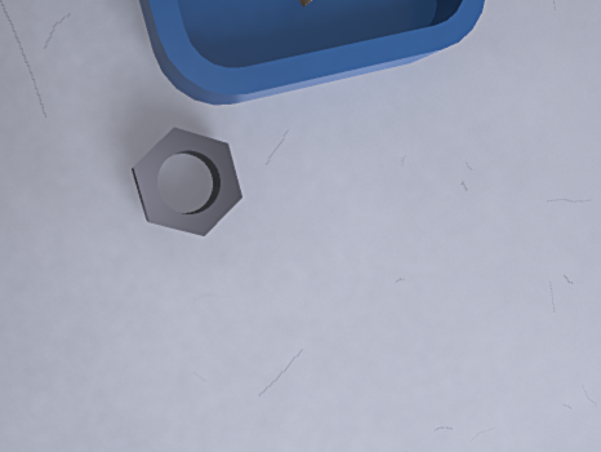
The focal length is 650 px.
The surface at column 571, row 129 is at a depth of 22 centimetres.
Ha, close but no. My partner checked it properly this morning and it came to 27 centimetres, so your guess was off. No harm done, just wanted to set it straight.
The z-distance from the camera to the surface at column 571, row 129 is 27 centimetres.
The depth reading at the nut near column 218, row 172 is 21.3 centimetres.
